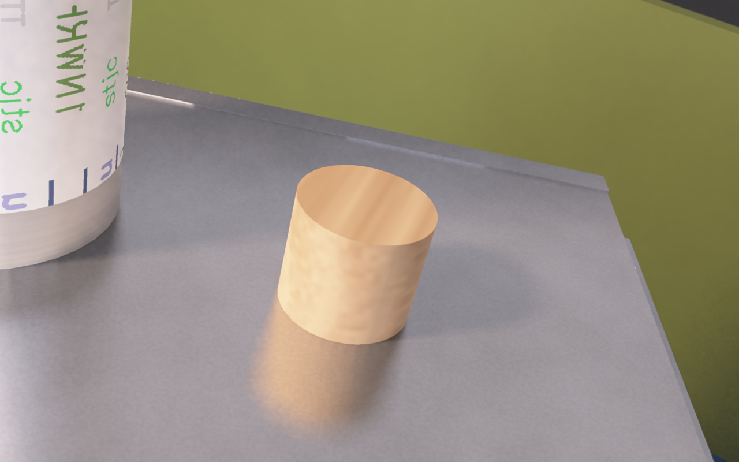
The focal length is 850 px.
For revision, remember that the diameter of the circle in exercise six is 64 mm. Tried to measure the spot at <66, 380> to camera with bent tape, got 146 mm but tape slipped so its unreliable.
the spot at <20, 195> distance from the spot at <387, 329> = 85 mm
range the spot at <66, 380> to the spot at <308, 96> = 703 mm
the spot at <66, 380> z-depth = 166 mm
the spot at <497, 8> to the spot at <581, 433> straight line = 593 mm
